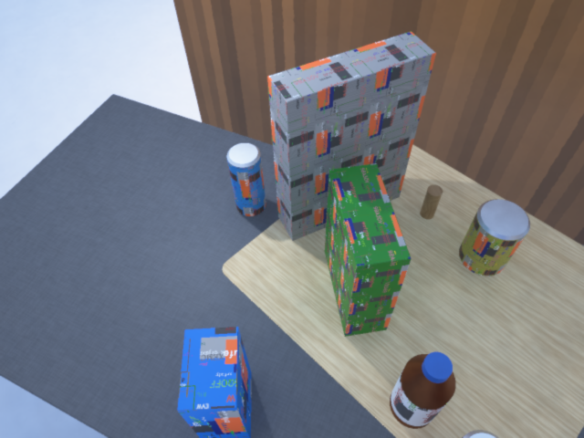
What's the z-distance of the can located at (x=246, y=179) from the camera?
about 74 cm

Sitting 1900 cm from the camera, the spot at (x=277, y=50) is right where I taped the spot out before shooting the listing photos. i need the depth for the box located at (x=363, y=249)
about 54 cm

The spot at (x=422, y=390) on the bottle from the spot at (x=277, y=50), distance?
about 85 cm

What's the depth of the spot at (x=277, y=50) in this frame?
It looks closer to 111 cm, so I'd double-check that 1900 cm.

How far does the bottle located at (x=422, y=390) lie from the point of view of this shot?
about 52 cm

